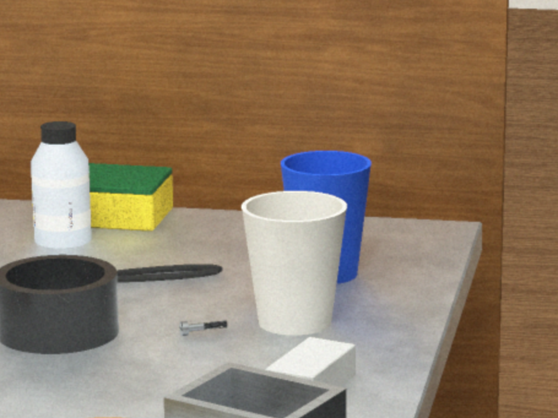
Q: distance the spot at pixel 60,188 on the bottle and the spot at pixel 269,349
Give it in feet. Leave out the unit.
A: 1
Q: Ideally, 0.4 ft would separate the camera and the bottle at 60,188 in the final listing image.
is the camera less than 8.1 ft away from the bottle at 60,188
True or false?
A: True.
